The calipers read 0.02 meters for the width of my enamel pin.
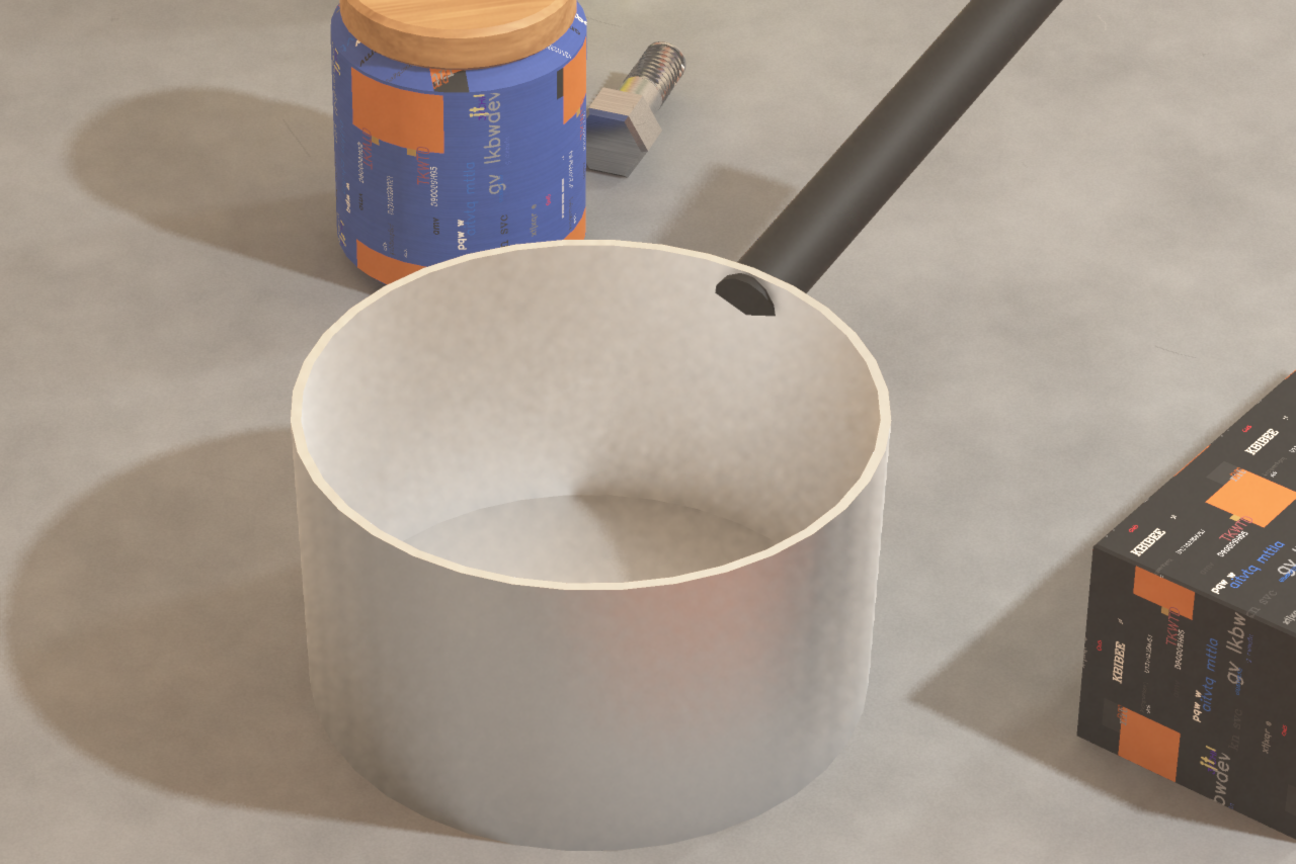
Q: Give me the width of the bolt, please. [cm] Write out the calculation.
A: Distance ≈ 157.8 cm
Edge pixels: (604, 87), (660, 128)
Span in the image = sqrt((660 - 604)^2 + (128 - 87)^2) = 69 px
Focal length ≈ 4630 px
Physical span = distance * span in the image / focal length = 157.8 * 69 / 4630 = 2.4 cm
